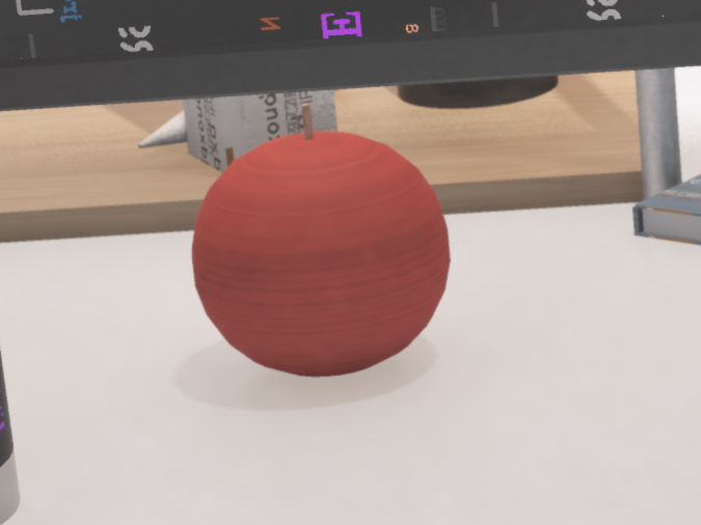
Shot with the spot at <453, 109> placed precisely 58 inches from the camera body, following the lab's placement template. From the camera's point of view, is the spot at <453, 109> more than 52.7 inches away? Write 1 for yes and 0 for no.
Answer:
1
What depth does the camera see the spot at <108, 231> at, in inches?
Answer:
54
